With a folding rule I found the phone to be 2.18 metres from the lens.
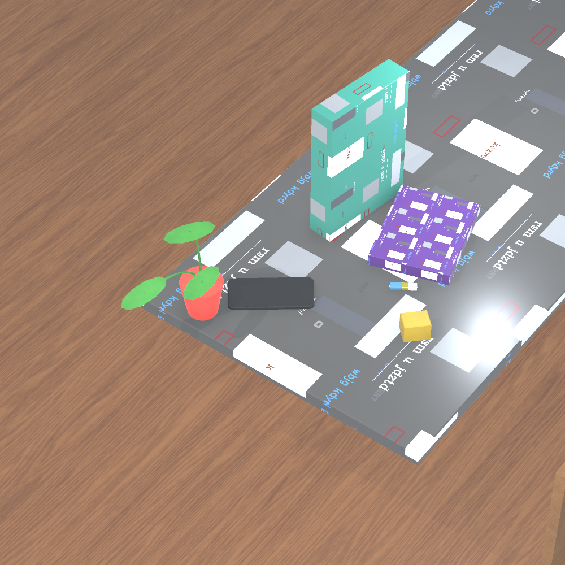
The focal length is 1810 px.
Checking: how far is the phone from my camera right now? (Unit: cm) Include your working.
Distance from the camera = 218.0 cm (your figure)
No estimate is needed, so the answer is 218.0 cm.
